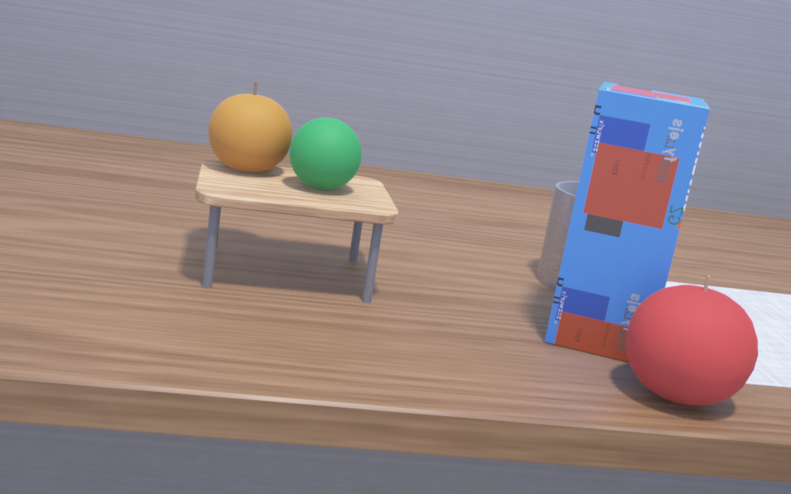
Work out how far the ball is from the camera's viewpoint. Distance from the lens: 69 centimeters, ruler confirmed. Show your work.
Depth ~ 69.0 cm (your figure)
So the depth is 69.0 cm.
